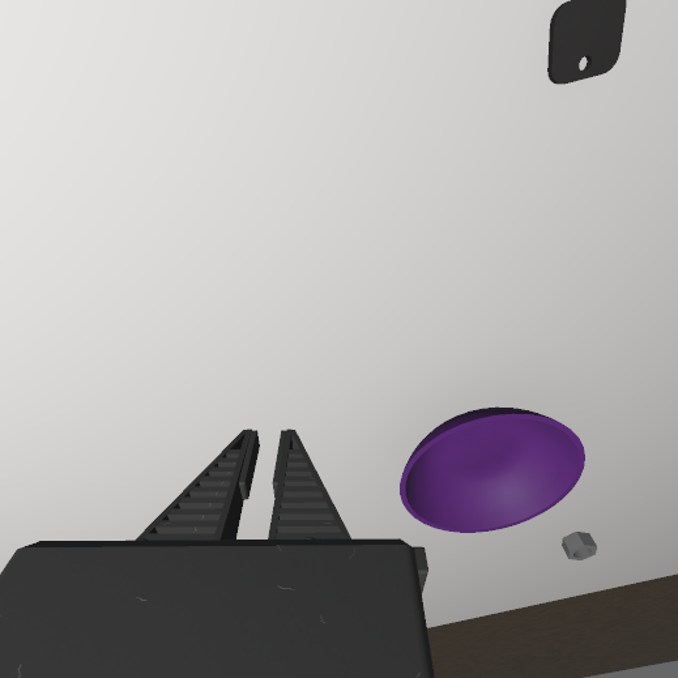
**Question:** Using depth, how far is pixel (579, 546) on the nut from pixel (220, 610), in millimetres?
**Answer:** 298

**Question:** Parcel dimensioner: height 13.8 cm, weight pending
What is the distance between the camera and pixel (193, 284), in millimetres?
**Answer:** 164

